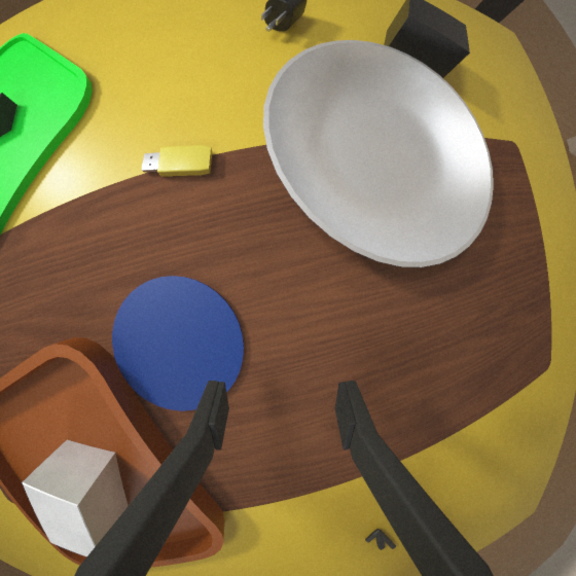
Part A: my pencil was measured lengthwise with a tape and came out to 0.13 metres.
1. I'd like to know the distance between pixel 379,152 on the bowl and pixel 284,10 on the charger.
0.139 metres
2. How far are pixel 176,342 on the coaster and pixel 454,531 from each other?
0.164 metres
